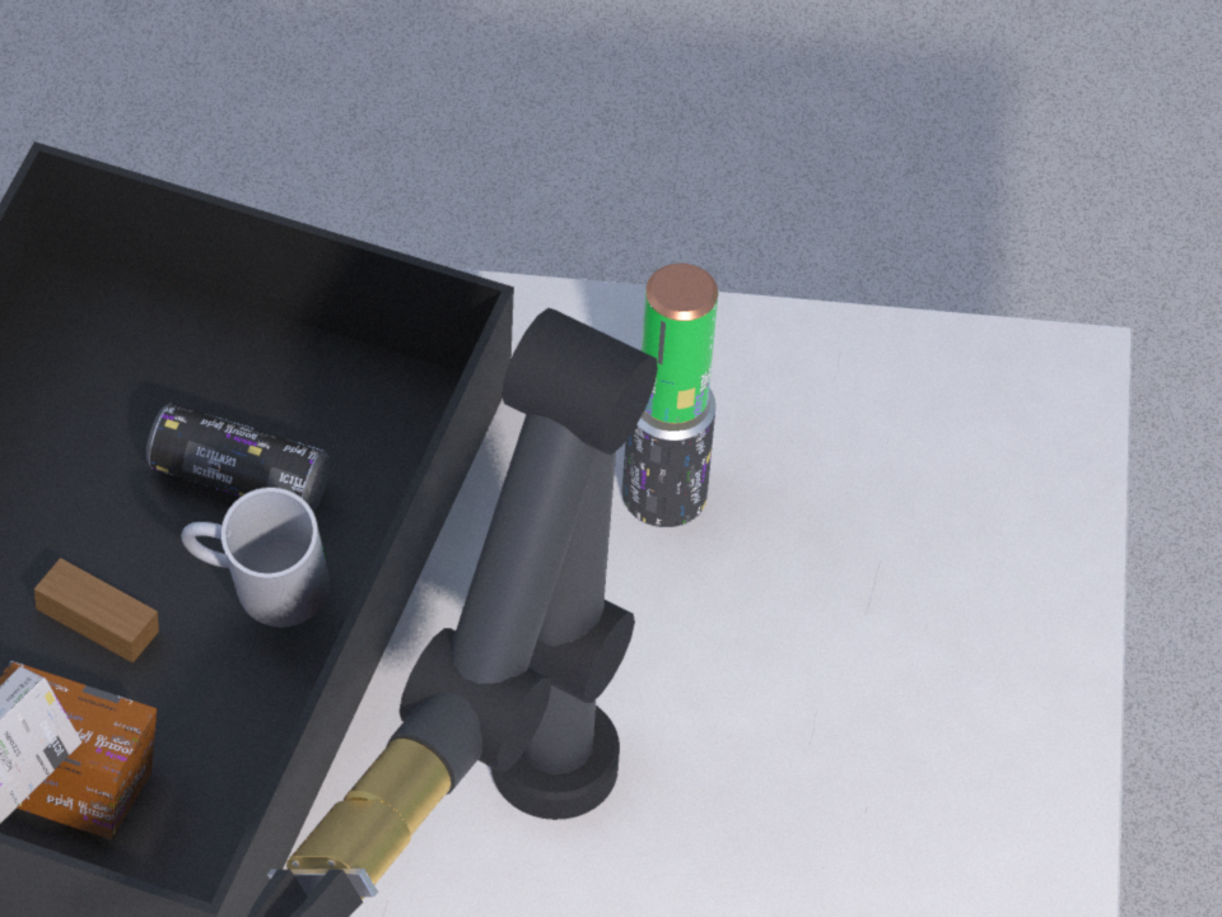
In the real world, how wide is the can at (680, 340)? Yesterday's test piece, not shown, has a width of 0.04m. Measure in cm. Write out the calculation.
Distance ≈ 358.6 cm
Opposite edges: (641, 340), (711, 346)
Size in the image = √((711 - 641)² + (346 - 340)²) = 70 px
Focal length ≈ 4890 px
Physical size = distance × size in the image / focal length = 358.6 × 70 / 4890 = 5.1 cm
